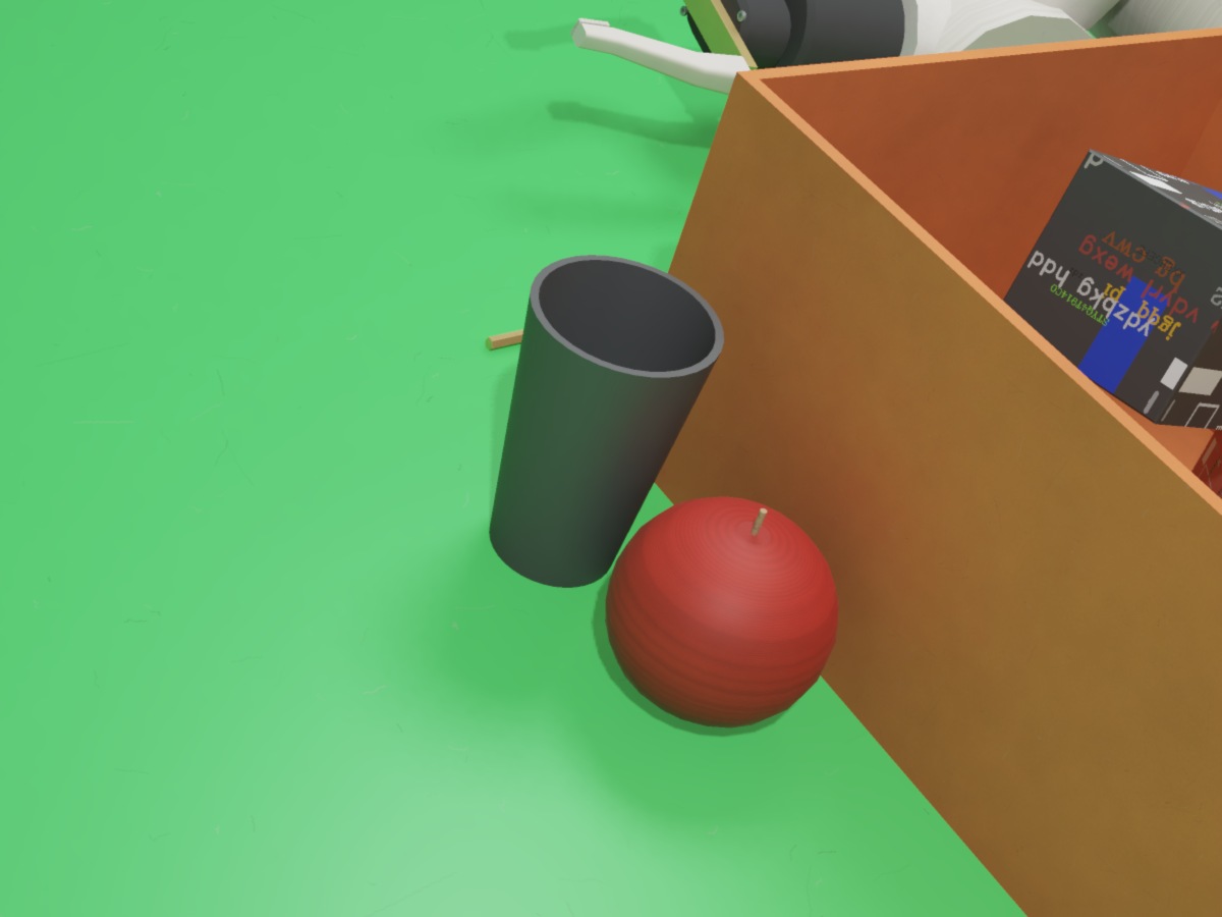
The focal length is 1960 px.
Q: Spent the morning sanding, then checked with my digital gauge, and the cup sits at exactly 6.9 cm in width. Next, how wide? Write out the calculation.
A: Actual span ≈ 6.9 cm (your figure)
Answer: 6.9 cm
